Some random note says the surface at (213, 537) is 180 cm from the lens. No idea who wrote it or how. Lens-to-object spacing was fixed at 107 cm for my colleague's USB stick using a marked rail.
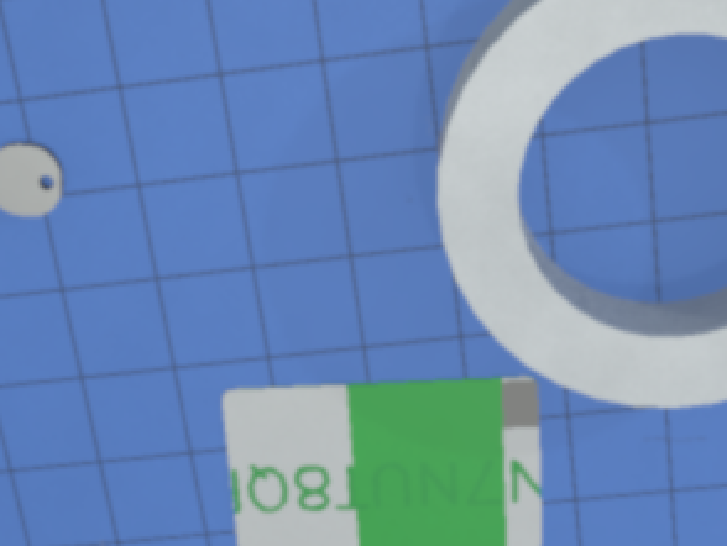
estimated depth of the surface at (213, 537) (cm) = 47
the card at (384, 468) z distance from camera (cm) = 46
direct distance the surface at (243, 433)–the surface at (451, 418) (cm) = 6
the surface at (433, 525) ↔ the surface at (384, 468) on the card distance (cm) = 2
